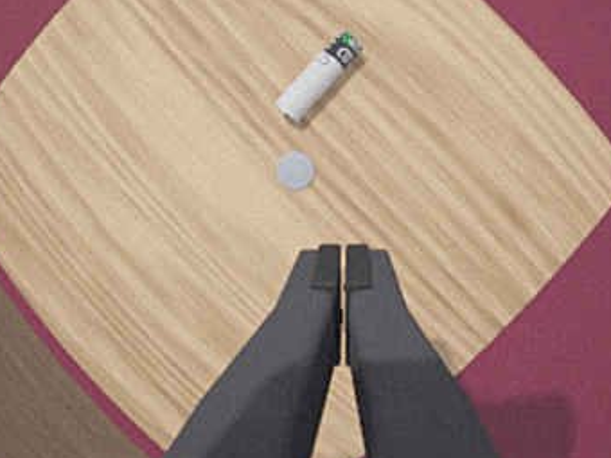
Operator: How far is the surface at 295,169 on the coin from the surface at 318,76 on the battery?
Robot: Just about 4.7 centimetres.
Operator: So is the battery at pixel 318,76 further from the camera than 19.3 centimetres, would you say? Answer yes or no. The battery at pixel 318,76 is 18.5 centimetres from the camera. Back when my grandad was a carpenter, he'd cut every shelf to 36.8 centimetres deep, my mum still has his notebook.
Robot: no
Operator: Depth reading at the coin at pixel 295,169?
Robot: Depth: 20 centimetres.
